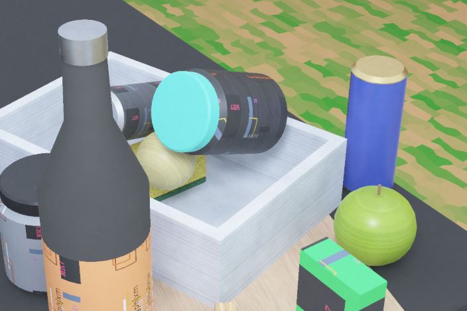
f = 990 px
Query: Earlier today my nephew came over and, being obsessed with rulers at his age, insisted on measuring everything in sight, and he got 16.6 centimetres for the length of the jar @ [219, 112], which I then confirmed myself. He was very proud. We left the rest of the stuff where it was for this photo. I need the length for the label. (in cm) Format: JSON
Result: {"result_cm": 16.6}
